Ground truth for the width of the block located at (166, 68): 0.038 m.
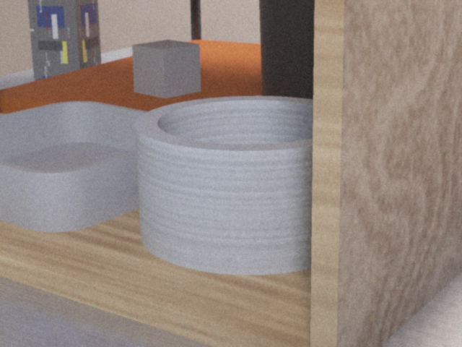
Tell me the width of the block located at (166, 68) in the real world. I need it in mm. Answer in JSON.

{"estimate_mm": 38}

